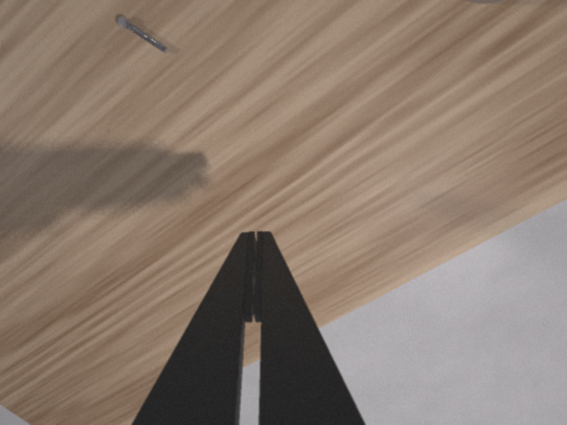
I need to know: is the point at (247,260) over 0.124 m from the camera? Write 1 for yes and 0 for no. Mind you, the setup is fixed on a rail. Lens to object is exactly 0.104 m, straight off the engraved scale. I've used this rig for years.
0
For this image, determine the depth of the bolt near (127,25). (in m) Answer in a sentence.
The camera is 0.135 m from the bolt near (127,25).
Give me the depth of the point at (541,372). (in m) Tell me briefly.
0.22 m from the camera.
